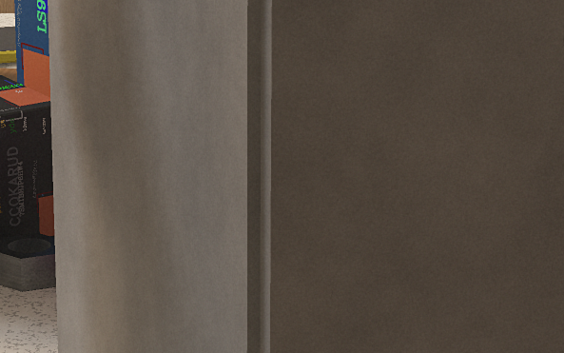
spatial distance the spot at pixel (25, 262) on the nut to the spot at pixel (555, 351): 0.452 m.
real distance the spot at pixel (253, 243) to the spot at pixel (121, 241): 0.147 m.
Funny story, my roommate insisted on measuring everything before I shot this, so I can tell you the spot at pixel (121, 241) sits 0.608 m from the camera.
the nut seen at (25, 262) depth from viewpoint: 0.882 m.
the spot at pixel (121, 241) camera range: 0.608 m.
